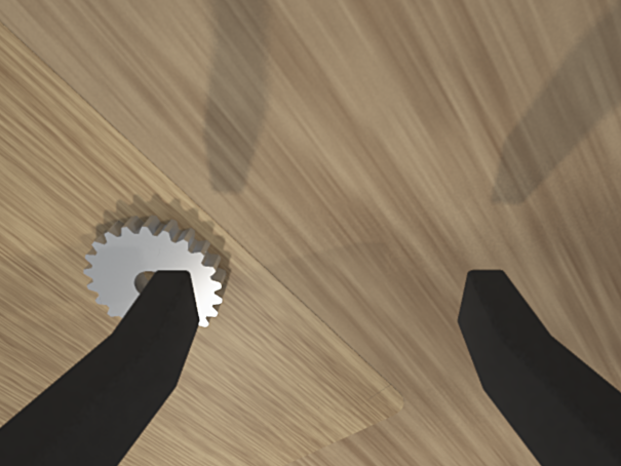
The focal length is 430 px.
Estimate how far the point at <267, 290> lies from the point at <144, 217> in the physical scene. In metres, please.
Around 0.046 m.
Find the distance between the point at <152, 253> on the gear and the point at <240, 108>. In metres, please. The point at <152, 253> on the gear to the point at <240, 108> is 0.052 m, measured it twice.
Straight line: 0.052 m.
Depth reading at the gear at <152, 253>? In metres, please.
It's 0.13 m away.
